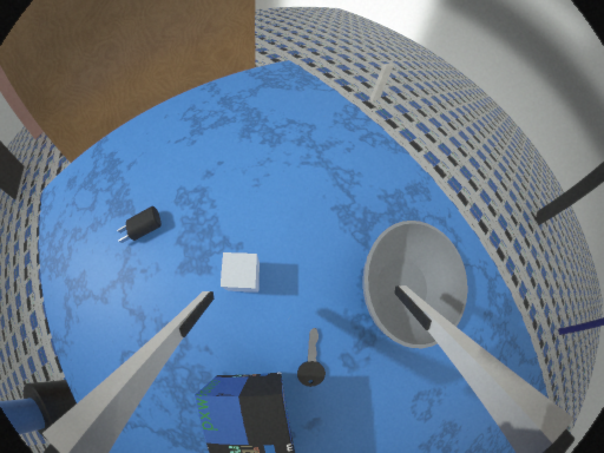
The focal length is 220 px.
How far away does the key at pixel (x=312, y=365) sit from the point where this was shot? Depth: 6.2 inches.
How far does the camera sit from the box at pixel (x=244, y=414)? The depth is 3.7 inches.
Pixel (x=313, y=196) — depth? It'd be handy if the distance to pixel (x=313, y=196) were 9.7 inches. The camera is 8.9 inches from pixel (x=313, y=196).
